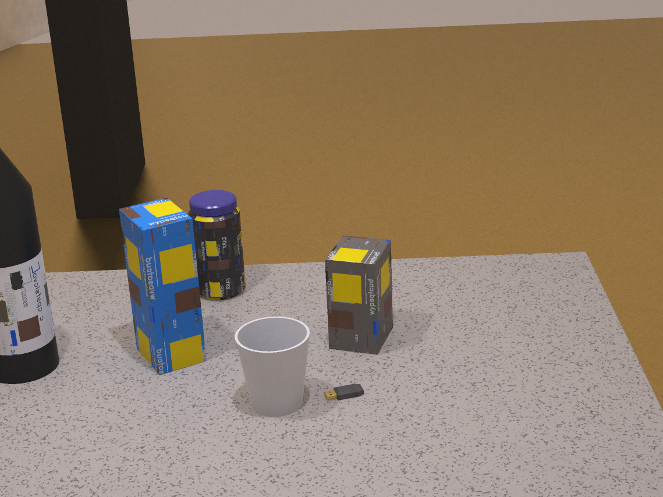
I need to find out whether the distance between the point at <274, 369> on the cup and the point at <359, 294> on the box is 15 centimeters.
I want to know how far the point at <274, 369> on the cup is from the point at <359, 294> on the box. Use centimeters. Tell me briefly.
Around 18 centimeters.
